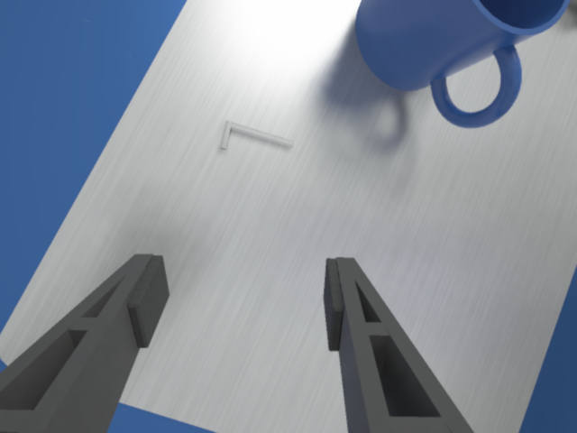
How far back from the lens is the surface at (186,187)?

Looks like 219 millimetres.

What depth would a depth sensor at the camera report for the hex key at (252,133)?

Its depth is about 228 millimetres.

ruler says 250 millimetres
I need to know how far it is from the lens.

You said it's 250 millimetres.

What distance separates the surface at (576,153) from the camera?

The depth is 353 millimetres.

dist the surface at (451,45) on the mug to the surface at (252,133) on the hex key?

Straight line: 129 millimetres.

